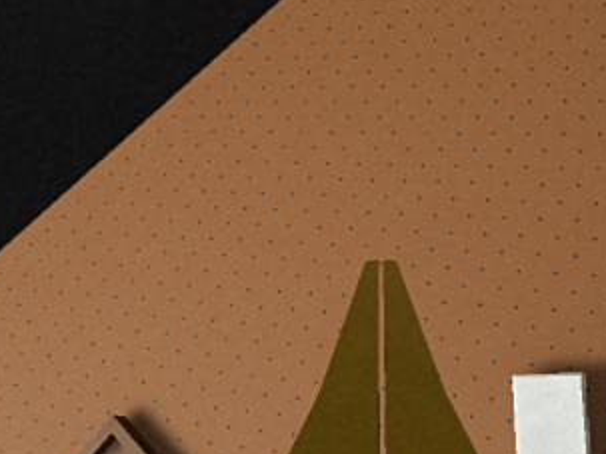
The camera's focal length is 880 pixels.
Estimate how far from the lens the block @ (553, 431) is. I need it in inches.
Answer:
15.4 inches
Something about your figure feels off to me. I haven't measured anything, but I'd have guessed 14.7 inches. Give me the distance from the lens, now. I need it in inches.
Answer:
15.4 inches
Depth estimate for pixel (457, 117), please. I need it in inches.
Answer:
18.2 inches
